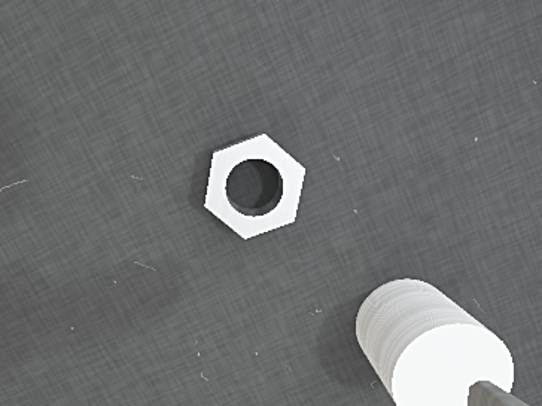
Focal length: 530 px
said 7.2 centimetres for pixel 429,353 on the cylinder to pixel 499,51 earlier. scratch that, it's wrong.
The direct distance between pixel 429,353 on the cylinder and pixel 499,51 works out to 13.3 centimetres.
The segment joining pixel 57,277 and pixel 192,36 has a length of 12.6 centimetres.
